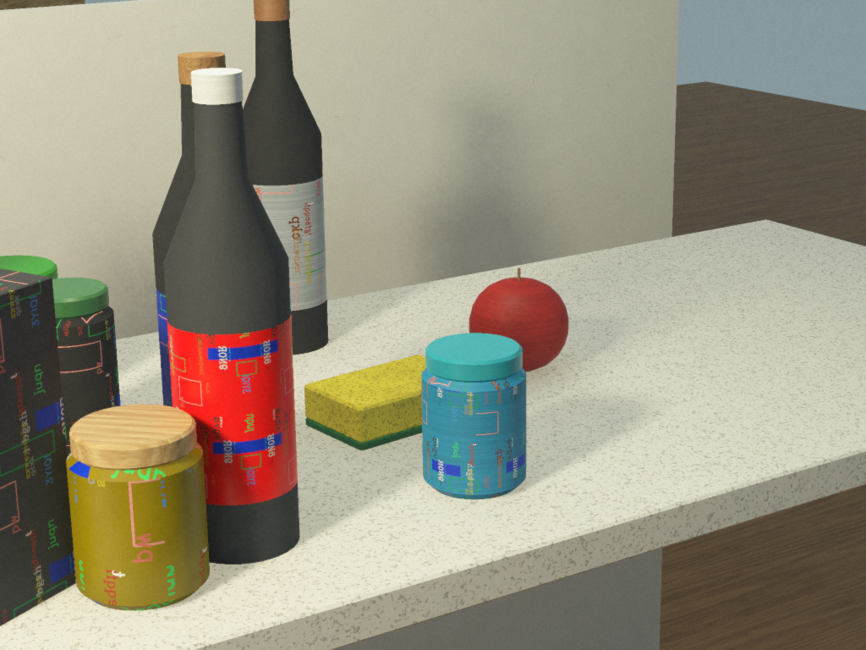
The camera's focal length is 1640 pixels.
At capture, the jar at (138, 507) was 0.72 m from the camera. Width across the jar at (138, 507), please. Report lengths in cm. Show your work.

Depth = 72.0 cm, as given
Edge pixels: (70, 513), (205, 501)
Size in pixels = √((205 - 70)² + (513 - 501)²) = 136 px
Actual size = depth · size in pixels / focal length = 72.0 · 136 / 1640 = 6.0 cm
